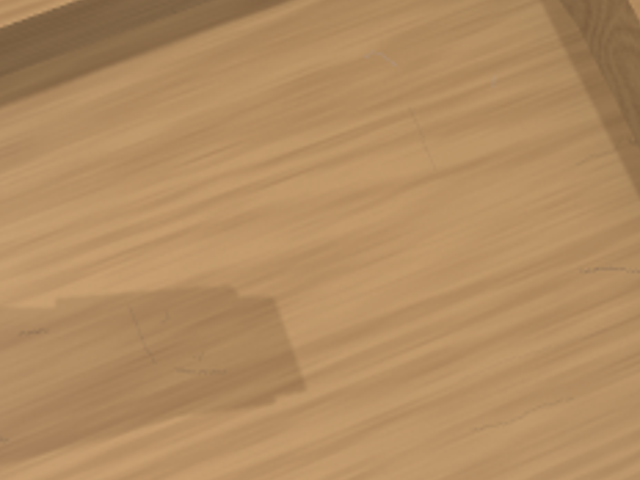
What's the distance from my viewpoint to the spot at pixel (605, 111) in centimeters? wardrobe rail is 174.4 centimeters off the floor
17
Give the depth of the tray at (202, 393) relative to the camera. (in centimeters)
14.7
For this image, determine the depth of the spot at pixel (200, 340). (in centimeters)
14.9
